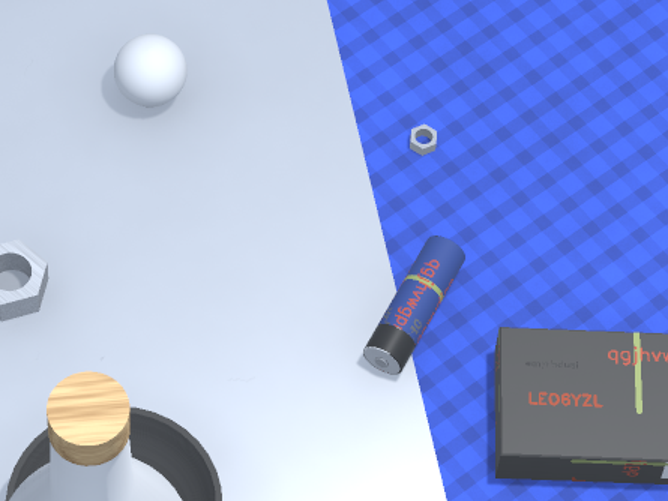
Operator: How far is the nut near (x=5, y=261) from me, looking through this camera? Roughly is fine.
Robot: 1.5 meters
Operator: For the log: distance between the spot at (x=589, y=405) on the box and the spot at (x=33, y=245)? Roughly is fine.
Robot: 0.3 meters
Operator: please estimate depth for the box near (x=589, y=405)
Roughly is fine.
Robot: 1.4 meters
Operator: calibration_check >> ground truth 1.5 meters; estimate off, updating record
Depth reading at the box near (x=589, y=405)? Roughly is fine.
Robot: 1.5 meters
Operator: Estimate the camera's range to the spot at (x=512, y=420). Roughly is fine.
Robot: 1.5 meters
